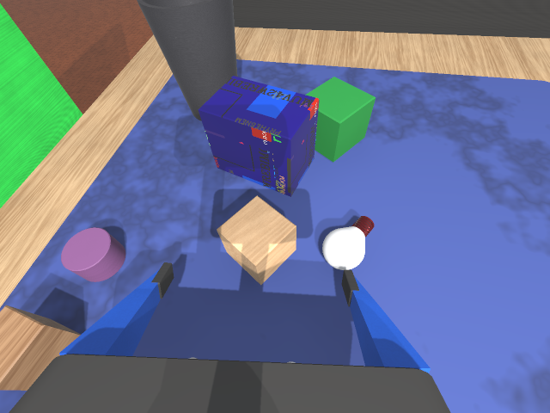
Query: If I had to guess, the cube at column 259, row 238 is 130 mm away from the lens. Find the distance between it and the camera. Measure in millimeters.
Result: 167 mm
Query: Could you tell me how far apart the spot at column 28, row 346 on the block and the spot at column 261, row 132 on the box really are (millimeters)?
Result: 171 mm
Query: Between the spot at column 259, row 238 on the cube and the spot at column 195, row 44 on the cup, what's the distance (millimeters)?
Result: 159 mm
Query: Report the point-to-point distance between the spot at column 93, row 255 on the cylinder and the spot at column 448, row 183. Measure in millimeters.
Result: 267 mm
